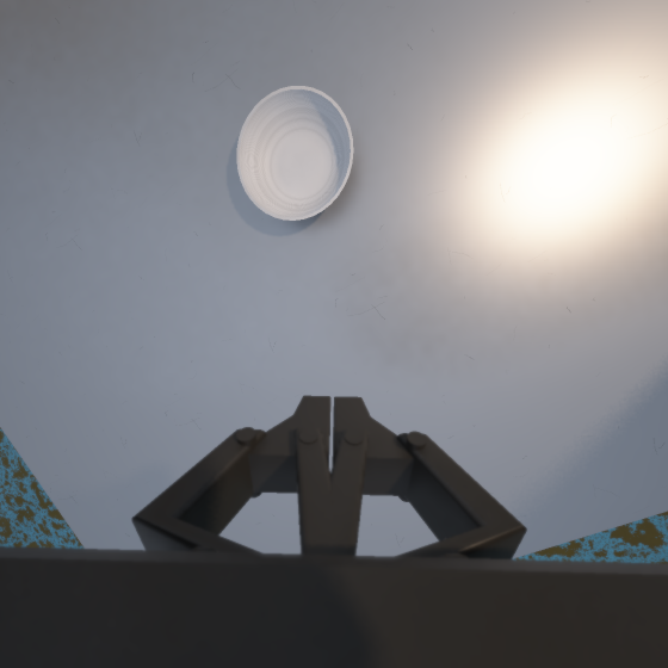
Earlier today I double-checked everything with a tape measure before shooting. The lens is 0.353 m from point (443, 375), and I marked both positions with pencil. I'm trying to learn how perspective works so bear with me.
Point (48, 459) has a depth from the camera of 0.525 m.
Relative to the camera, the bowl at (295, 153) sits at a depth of 0.34 m.
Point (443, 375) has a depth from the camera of 0.353 m.
